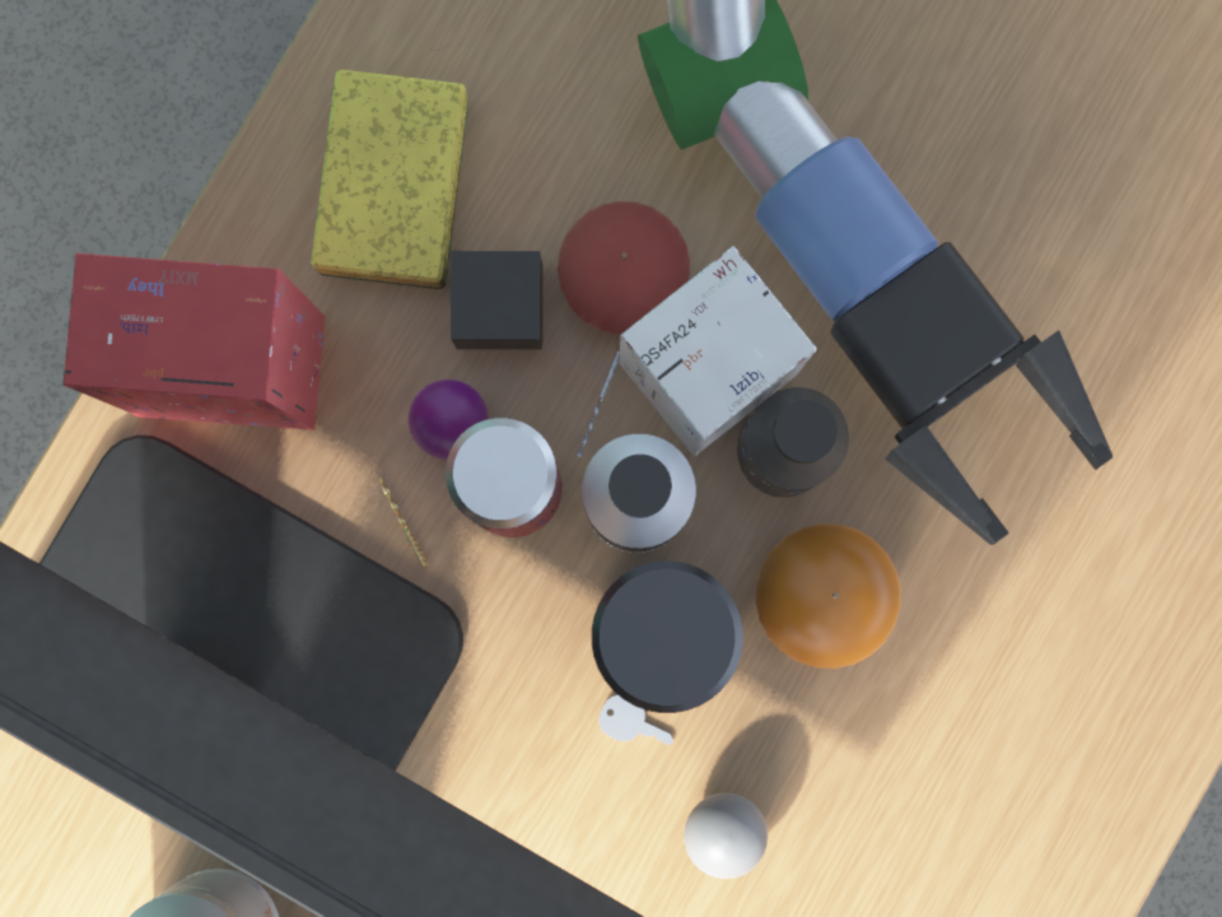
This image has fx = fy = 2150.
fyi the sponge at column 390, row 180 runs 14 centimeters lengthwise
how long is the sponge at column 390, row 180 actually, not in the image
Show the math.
Real size = 14.0 cm (given)
There's nothing to calculate: the length is 14.0 cm.
